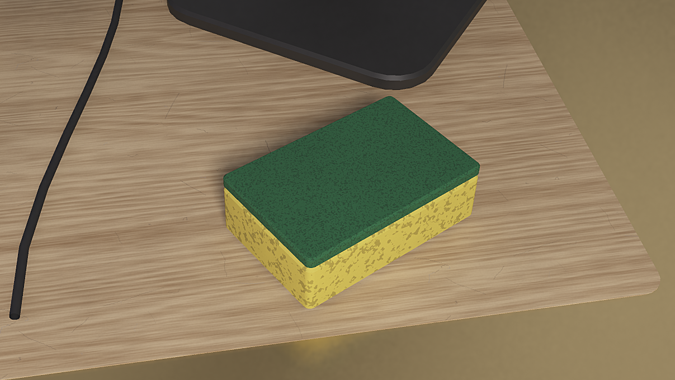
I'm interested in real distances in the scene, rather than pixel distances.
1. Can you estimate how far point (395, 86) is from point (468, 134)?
5.1 cm.
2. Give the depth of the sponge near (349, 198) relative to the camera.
43.7 cm.
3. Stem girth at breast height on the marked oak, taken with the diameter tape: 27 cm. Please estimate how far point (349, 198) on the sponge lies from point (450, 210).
5.3 cm.
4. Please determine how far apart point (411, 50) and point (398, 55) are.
0.9 cm.
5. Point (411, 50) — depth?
55.9 cm.
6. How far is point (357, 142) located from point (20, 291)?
16.3 cm.
